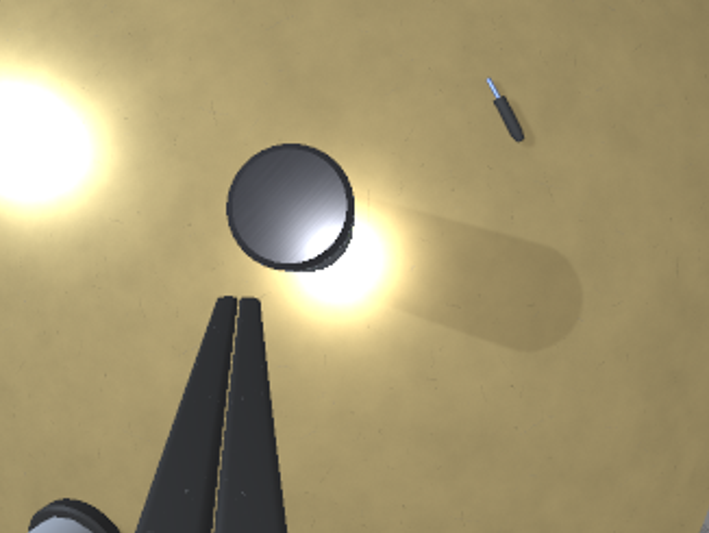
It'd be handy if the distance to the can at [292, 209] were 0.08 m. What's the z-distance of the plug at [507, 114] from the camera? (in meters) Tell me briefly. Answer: Somewhere near 0.371 m.
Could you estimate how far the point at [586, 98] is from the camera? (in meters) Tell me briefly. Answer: About 0.382 m.
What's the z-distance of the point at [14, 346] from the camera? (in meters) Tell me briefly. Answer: Depth: 0.377 m.
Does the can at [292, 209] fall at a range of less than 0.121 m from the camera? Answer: No.
